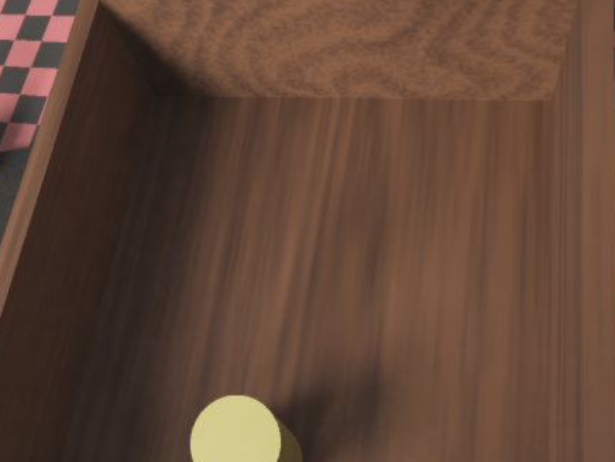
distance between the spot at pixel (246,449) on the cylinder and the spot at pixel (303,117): 14 centimetres
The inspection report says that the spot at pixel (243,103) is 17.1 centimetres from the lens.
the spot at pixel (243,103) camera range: 17.1 centimetres
